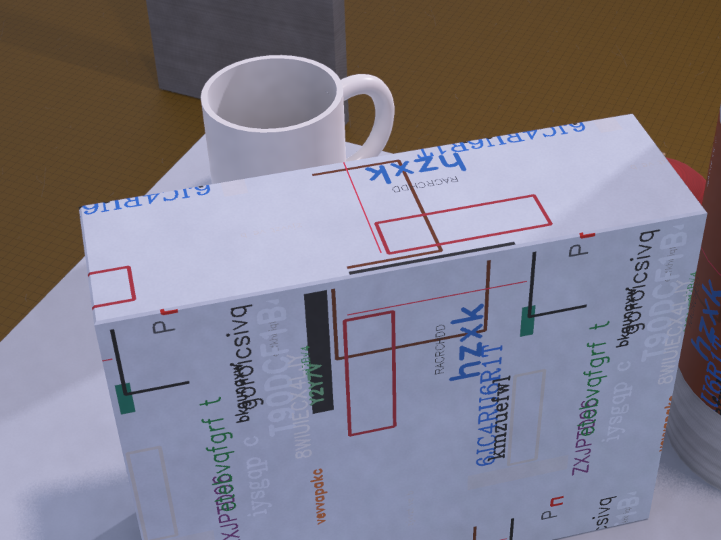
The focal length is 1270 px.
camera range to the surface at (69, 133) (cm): 211.6
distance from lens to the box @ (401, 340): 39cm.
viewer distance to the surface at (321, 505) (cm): 43.1
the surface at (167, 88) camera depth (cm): 208.6
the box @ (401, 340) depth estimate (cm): 39
